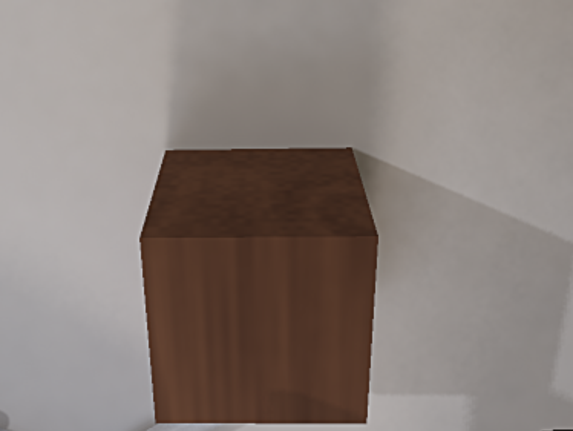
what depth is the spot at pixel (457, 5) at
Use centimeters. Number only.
18.4
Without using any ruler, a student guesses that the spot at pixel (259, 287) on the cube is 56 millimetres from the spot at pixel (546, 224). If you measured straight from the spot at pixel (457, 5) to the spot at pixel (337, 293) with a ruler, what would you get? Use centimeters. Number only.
7.6
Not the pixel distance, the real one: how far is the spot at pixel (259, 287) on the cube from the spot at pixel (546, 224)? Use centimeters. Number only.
9.1
